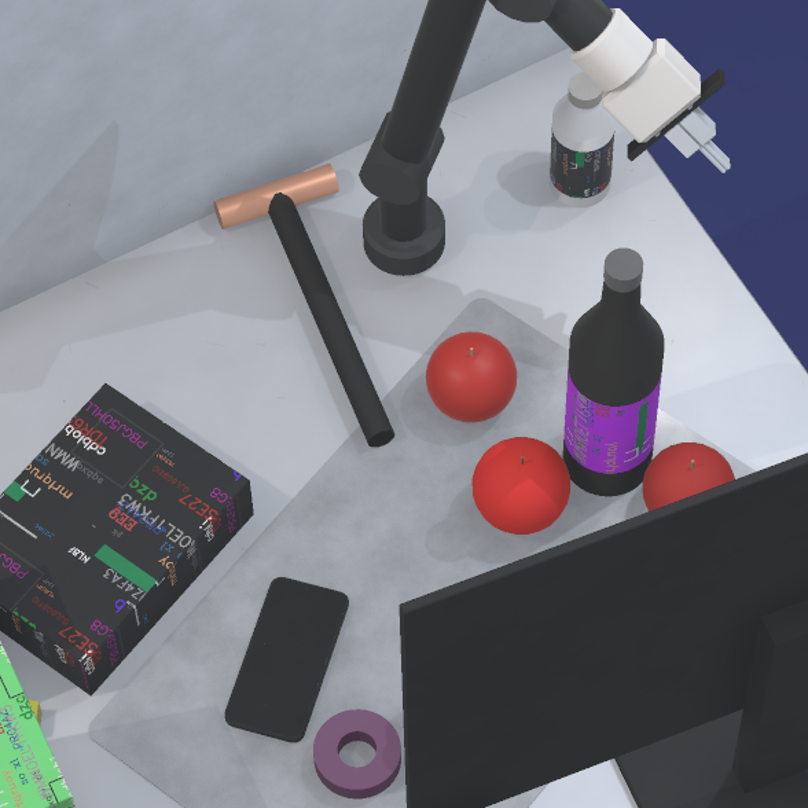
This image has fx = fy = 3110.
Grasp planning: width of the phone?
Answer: It's about 7 cm across.
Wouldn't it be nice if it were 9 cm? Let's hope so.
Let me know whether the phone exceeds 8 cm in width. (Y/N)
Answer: N
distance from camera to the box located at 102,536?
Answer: About 258 cm.
